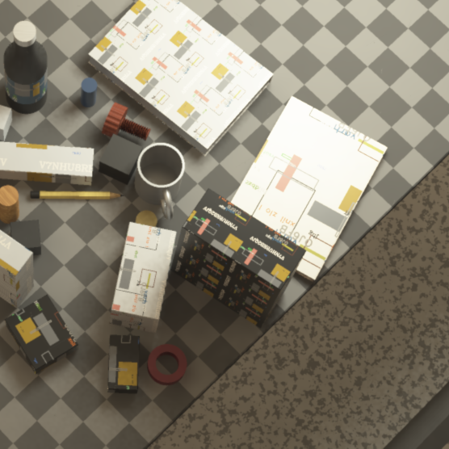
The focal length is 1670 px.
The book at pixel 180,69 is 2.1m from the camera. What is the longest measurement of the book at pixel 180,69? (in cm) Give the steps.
Depth = 210.0 cm, as given
Opposite edges: (120, 20), (240, 115)
Apparent span = sqrt((240 - 120)^2 + (115 - 20)^2) = 153 px
Physical span = depth * apparent span / focal length = 210.0 * 153 / 1670 = 19.2 cm
